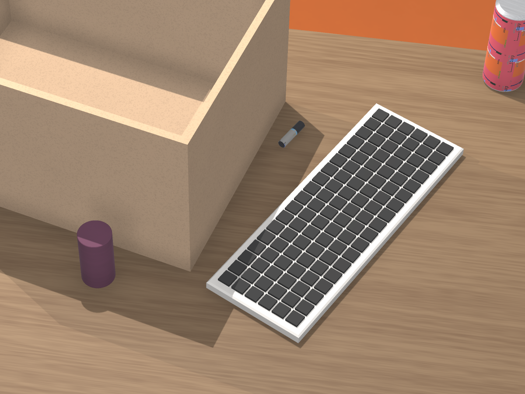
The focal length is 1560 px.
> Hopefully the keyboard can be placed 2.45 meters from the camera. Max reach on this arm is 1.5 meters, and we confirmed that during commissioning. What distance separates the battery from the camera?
~1.95 meters.
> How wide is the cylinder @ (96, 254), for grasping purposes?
~0.04 meters.
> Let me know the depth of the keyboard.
~1.85 meters.
